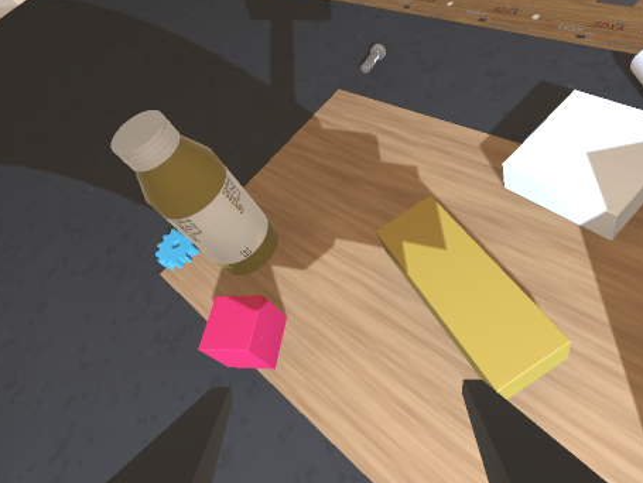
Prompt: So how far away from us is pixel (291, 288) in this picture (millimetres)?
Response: 274

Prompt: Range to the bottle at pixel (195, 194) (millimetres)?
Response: 236

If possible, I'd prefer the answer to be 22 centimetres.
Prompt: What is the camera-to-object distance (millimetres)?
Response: 236

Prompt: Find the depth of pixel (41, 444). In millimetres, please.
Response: 286

